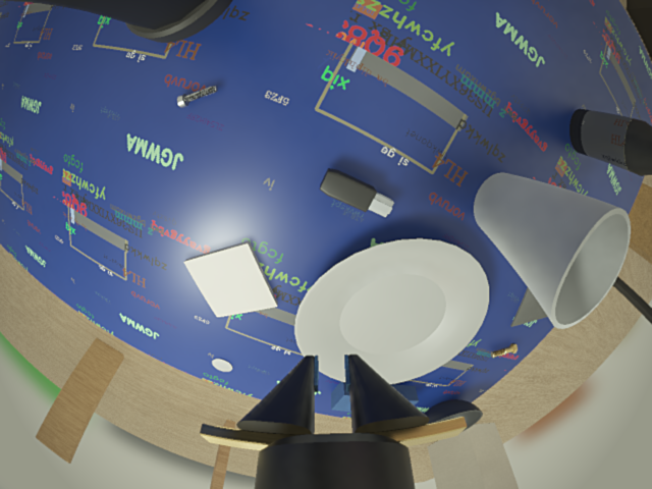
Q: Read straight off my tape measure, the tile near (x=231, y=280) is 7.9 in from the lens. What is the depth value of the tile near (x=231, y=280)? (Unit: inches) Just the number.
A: 7.9
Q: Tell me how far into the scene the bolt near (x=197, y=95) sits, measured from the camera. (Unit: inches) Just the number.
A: 5.3
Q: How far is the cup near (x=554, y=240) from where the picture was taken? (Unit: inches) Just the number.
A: 3.5
